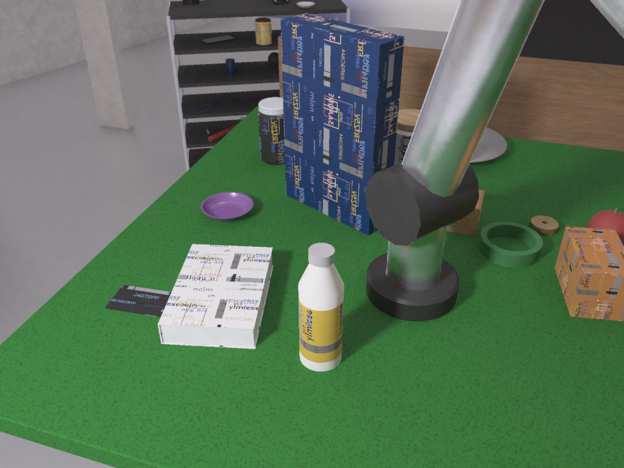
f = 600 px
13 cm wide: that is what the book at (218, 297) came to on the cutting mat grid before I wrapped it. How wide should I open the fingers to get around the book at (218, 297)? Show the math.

Actual size = 13.0 cm (from the question)
There's nothing to calculate: the width is 13.0 cm.
